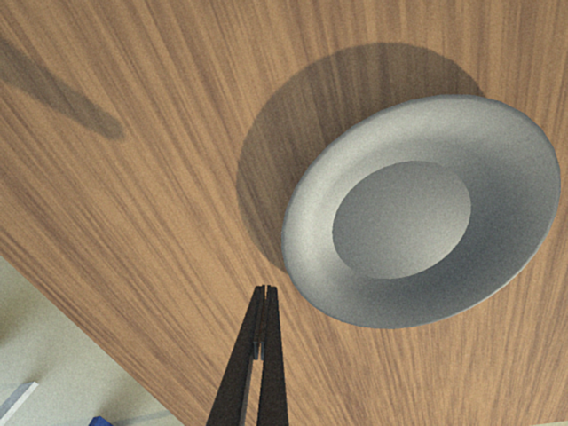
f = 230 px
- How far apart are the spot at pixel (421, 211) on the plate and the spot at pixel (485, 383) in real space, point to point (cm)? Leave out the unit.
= 28.5
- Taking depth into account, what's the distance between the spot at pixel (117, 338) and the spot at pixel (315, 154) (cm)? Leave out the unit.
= 29.2
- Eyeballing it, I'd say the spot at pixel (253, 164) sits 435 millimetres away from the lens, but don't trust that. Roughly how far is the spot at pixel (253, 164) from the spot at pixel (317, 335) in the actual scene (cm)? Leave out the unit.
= 19.7
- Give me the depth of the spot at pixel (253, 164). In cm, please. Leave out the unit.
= 16.7
